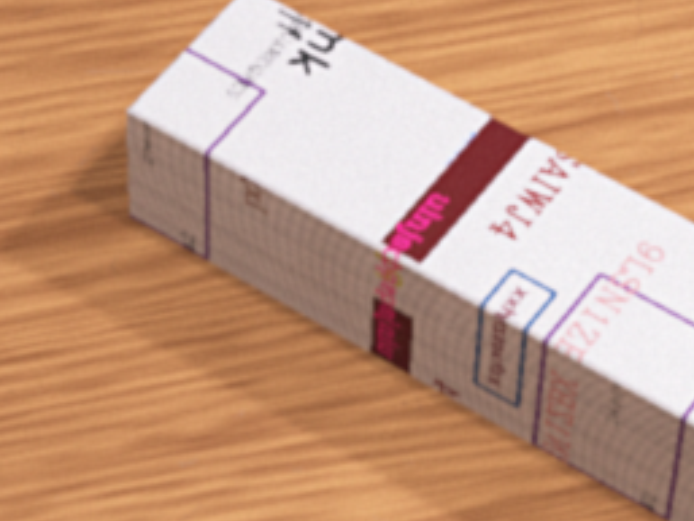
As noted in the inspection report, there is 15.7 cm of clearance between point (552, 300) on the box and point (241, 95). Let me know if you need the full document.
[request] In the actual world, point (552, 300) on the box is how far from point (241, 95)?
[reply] 15.7 cm
